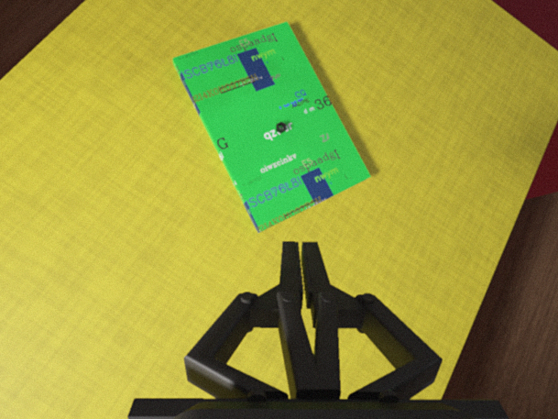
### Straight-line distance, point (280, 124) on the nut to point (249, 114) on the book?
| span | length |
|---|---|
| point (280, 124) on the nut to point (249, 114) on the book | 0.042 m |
It comes to 0.042 m.

